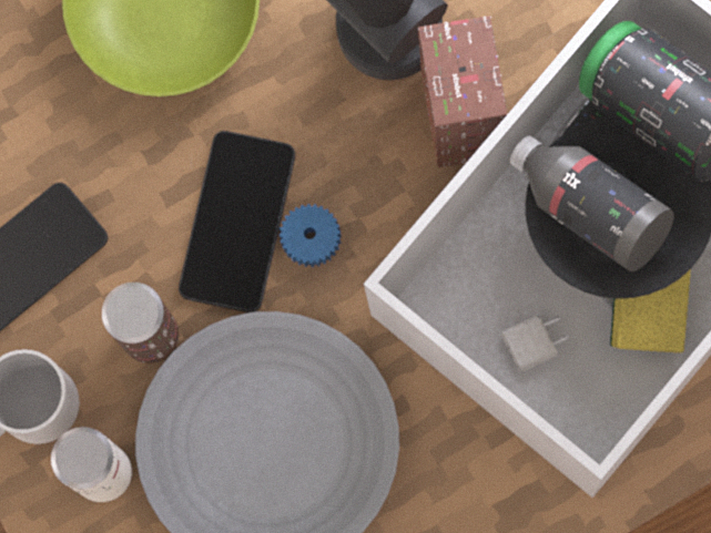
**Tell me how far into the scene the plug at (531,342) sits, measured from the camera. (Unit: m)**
It's 2.46 m away.

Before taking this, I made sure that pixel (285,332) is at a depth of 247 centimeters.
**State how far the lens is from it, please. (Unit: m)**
The camera is 2.47 m from pixel (285,332).

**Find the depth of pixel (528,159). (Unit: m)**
2.38 m.

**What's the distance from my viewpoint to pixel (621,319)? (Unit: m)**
2.42 m from the camera.

